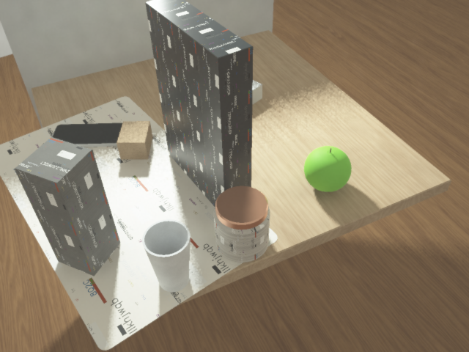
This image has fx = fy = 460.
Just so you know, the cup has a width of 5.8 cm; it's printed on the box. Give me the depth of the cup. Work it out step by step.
Actual size = 5.8 cm (your figure)
Edges: (147, 255), (189, 255)
Size in the image = 189 - 147 = 42 px
Distance = focal length · actual size / size in the image = 460 · 5.8 / 42 = 63.5 cm
